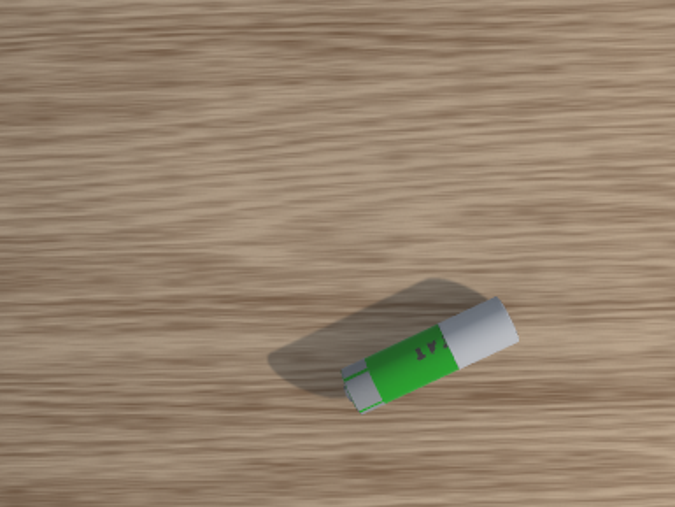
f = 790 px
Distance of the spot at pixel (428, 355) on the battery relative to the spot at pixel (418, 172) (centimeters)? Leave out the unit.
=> 5.3
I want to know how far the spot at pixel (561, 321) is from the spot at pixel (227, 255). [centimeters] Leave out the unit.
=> 10.1
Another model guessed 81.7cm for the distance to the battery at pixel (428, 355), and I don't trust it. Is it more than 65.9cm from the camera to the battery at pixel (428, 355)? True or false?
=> false
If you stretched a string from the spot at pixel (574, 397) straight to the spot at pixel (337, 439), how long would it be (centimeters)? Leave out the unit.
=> 7.1
